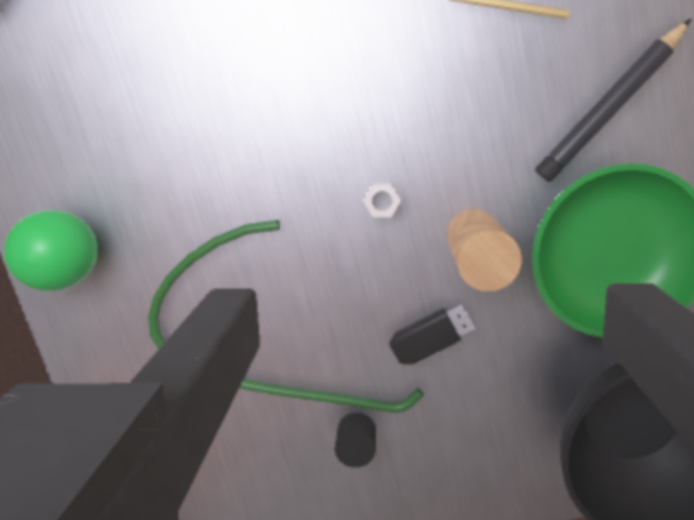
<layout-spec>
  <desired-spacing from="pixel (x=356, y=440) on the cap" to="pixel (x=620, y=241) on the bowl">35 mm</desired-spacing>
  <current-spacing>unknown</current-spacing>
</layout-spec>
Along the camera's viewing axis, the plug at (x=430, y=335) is 302 mm out.
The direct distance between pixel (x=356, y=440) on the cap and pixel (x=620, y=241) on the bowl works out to 171 mm.
